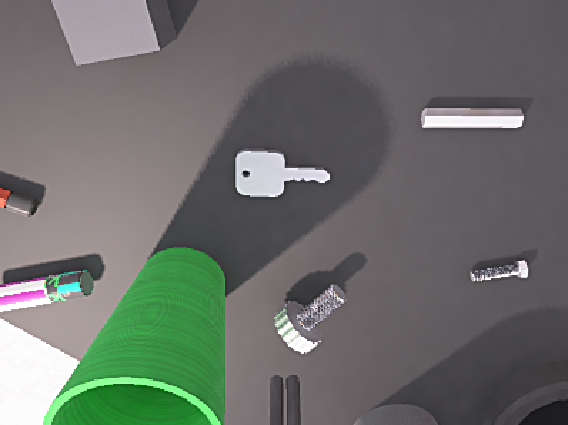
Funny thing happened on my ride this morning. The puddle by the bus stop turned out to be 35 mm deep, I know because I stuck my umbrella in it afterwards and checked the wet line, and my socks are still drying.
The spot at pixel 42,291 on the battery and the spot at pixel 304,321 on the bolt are 140 mm apart.
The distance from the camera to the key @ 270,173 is 233 mm.
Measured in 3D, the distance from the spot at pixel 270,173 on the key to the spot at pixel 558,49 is 144 mm.
